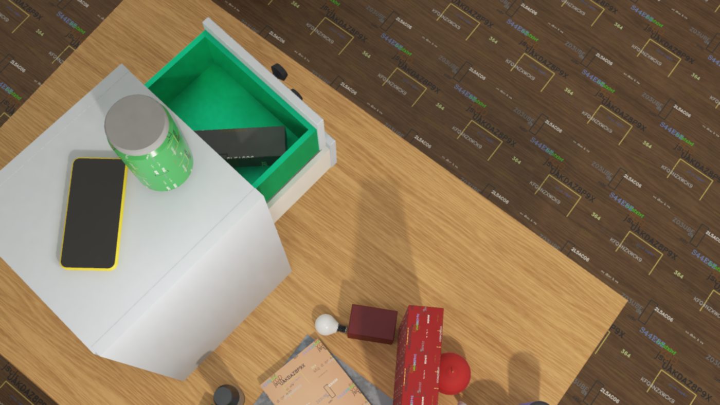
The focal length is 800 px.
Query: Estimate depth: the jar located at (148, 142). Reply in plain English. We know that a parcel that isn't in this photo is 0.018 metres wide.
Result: 0.897 metres, roughly.
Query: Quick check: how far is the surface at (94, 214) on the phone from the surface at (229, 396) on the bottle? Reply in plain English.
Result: Looks like 0.455 metres.
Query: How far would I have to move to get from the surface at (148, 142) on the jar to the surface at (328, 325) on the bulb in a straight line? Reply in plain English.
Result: About 0.654 metres, straight-line.
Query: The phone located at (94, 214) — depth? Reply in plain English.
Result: Maybe 1.018 metres.
